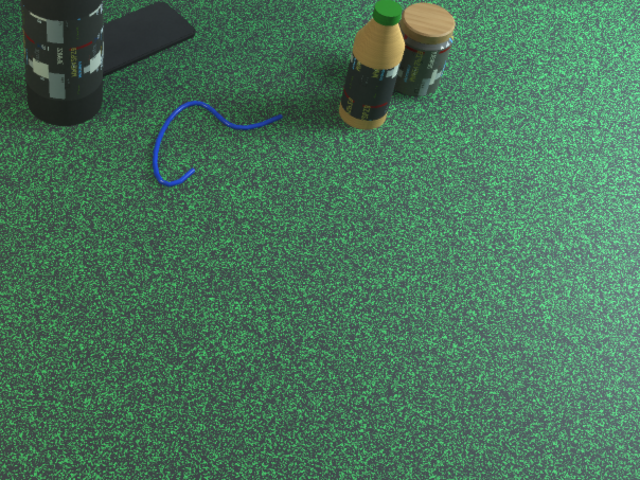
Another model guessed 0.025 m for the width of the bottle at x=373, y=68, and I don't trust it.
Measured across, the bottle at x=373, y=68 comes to 0.054 m.
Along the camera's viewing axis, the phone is 1.34 m out.
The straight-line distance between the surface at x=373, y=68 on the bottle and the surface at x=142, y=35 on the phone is 0.307 m.
